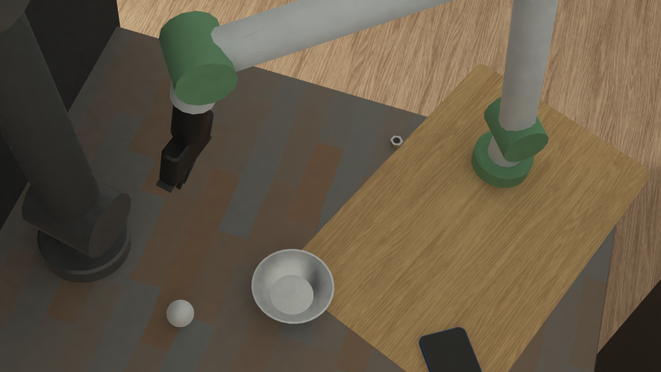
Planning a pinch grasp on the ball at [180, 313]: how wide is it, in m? About 0.04 meters
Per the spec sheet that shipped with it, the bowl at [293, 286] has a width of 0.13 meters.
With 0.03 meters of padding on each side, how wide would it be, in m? 0.19 meters
